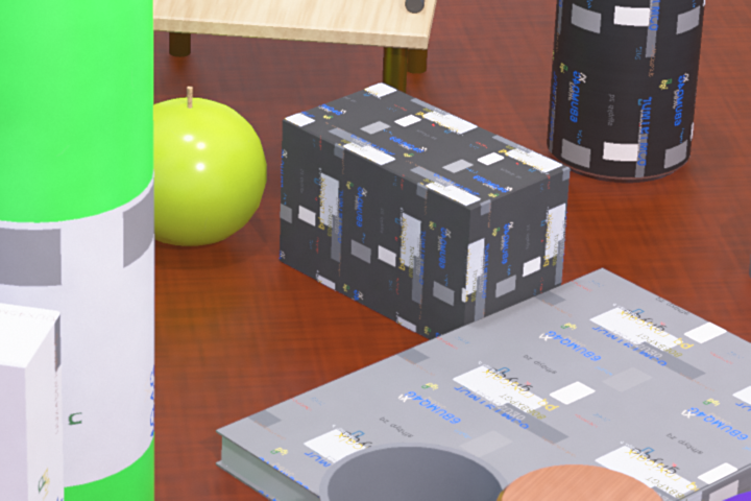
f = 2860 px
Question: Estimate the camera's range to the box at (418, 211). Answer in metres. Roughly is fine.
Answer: Around 1.3 m.

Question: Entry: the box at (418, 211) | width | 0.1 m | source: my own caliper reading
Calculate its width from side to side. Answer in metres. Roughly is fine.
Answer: 0.1 m.

